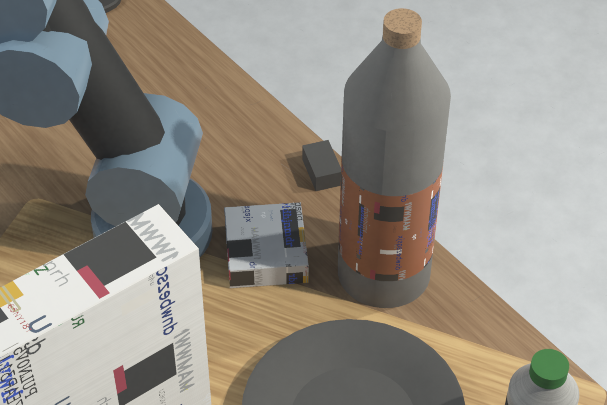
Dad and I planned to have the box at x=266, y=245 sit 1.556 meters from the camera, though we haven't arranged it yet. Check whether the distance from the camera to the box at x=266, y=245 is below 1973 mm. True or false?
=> true
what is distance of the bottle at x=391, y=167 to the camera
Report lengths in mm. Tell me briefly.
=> I'd estimate 1149 mm.
